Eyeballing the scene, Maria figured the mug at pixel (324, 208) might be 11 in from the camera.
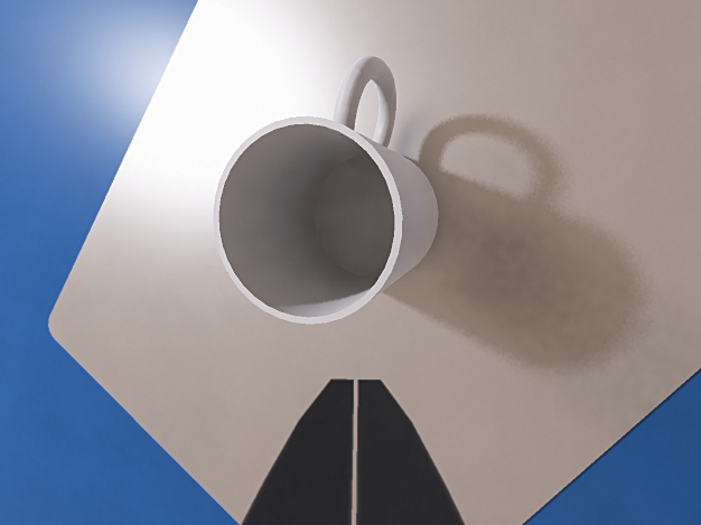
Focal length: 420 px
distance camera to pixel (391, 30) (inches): 10.3
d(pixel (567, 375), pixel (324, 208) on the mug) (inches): 7.2
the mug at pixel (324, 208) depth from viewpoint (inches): 11.2
